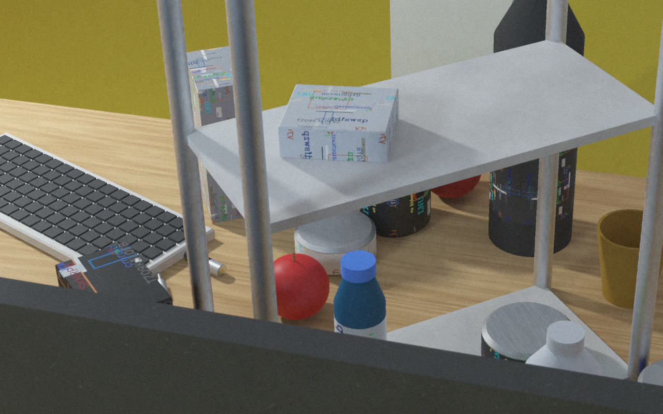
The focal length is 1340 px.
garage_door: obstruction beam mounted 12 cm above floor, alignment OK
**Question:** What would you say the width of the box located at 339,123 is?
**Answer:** 9 cm

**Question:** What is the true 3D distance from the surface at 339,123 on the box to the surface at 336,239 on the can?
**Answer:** 36.5 cm

